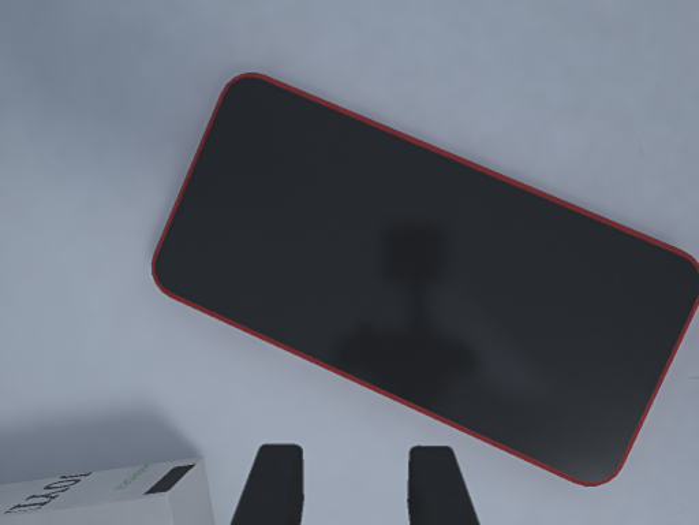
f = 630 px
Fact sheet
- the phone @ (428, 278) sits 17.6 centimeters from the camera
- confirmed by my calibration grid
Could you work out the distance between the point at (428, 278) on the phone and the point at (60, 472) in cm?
12.7
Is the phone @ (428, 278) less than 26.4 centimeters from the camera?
yes
